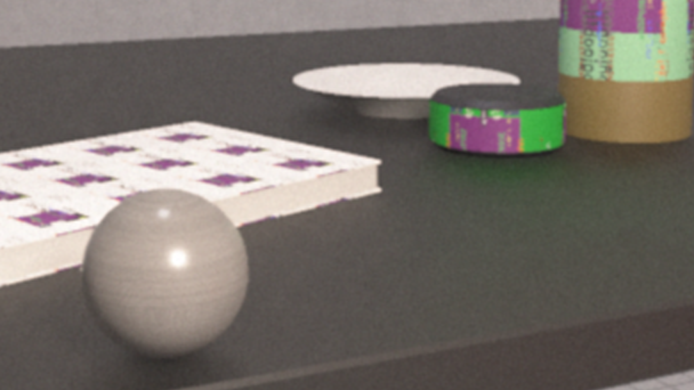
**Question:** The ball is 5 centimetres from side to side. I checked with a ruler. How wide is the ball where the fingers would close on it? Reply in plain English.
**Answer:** 5 centimetres

